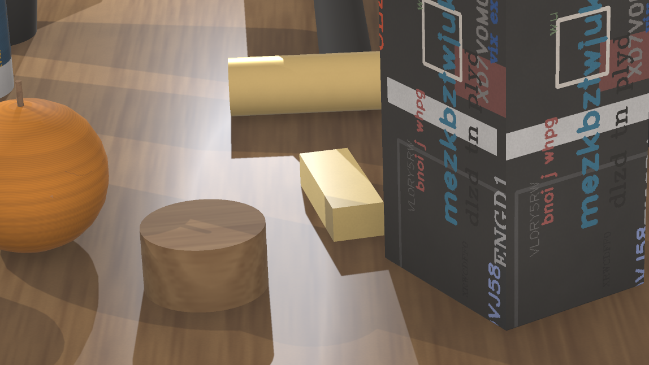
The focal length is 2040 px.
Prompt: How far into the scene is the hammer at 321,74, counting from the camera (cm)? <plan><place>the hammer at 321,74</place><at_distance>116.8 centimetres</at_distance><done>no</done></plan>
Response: Approx. 92.2 centimetres

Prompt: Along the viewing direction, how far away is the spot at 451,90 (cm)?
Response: Approx. 72.1 centimetres

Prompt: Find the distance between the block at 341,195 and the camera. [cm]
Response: Approx. 81.2 centimetres

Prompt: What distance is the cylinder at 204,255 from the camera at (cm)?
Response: Approx. 74.3 centimetres

